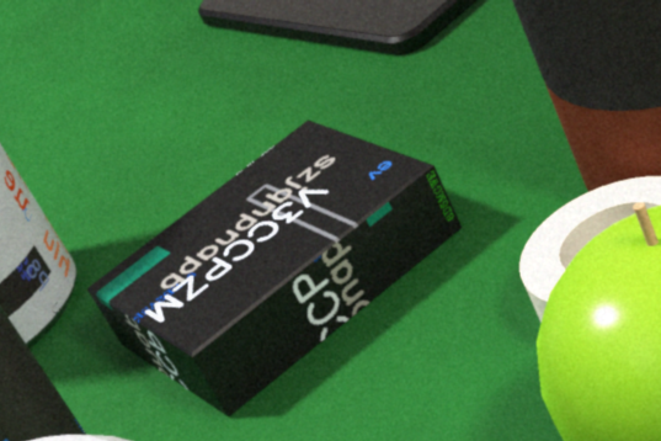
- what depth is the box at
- 49.8 centimeters
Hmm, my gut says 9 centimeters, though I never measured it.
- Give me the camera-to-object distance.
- 49.8 centimeters
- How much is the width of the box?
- 10.3 centimeters
